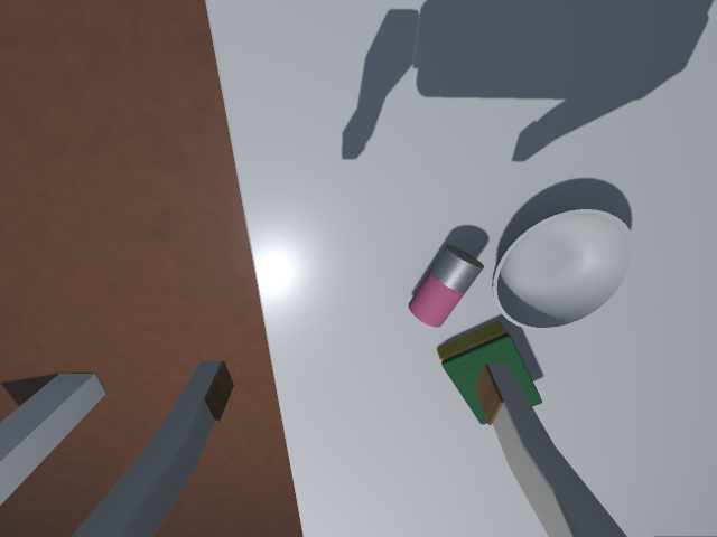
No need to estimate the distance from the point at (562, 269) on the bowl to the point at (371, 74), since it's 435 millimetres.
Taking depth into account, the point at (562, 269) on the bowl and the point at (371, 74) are 435 millimetres apart.
